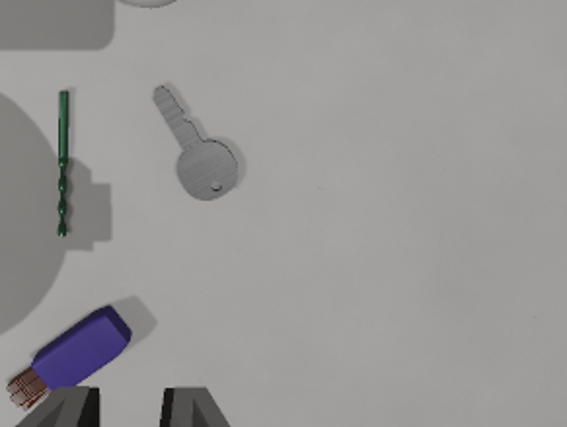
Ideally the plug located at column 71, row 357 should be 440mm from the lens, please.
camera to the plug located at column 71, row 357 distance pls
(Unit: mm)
It's about 283mm away.
